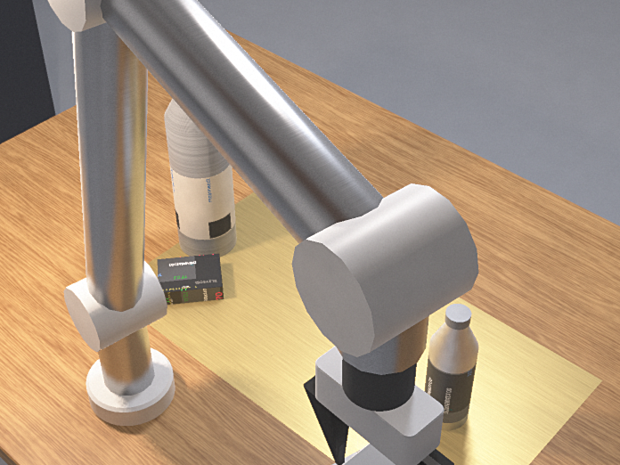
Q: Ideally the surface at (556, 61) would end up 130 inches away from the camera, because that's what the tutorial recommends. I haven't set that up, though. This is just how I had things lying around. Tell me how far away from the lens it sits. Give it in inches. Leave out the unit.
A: 132.2
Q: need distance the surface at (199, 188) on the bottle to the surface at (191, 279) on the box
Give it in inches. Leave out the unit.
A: 5.2
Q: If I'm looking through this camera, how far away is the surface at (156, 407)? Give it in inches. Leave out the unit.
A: 50.1
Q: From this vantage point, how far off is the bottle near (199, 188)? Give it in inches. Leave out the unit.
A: 55.8
